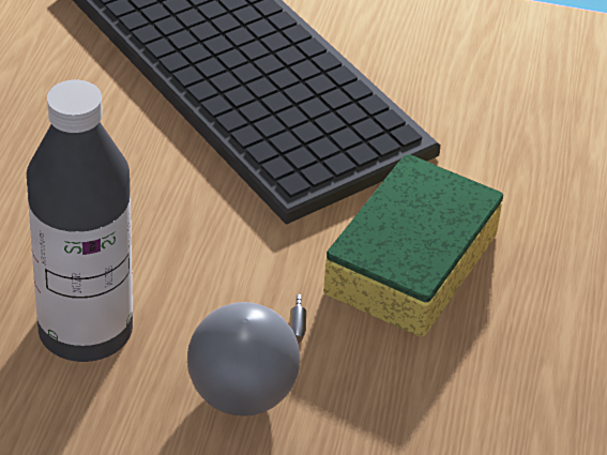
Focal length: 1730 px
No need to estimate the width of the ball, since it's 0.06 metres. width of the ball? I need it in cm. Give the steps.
Real span ≈ 6.0 cm, as given
Answer: 6.0 cm
